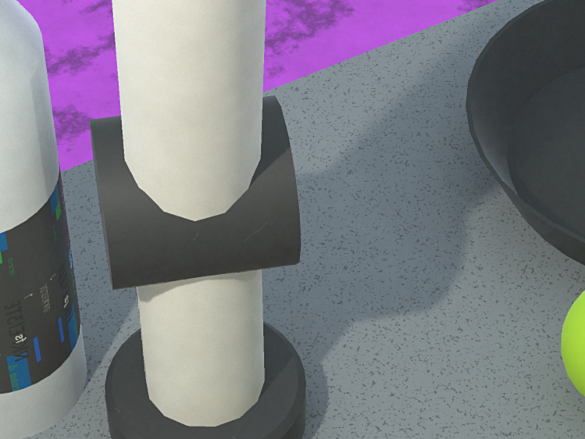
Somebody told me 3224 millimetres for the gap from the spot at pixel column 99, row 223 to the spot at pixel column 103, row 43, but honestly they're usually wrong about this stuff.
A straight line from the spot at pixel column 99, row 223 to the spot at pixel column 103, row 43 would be 1539 millimetres long.
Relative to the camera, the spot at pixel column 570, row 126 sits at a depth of 1099 millimetres.
